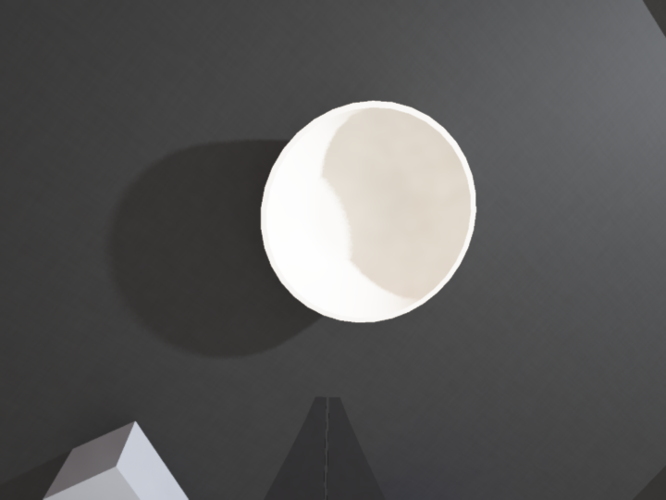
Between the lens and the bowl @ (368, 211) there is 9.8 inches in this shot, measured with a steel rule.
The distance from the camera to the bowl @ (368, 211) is 9.8 inches.
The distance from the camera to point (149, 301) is 9.5 inches.
